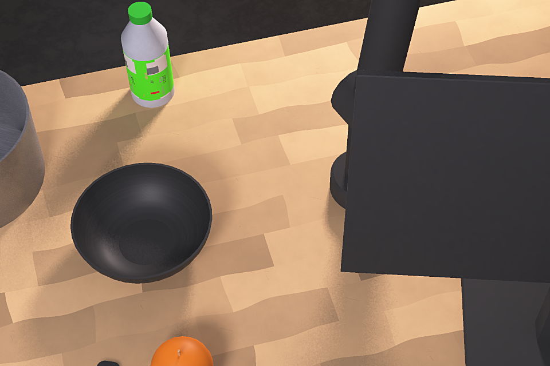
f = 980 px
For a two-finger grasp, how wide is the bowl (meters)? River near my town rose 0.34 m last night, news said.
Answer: about 0.17 m
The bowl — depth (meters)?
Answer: about 1.25 m
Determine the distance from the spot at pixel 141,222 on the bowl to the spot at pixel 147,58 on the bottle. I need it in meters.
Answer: about 0.22 m
